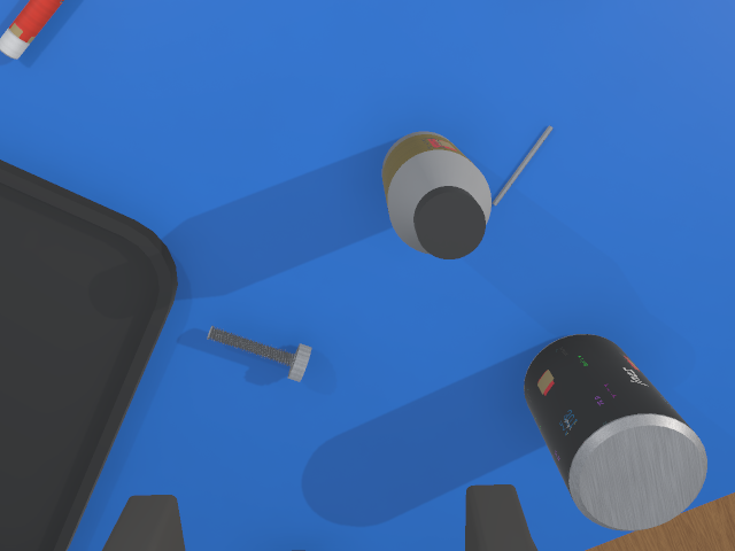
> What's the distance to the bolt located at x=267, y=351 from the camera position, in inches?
16.7 inches
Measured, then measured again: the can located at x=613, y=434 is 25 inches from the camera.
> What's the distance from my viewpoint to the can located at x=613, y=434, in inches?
25 inches
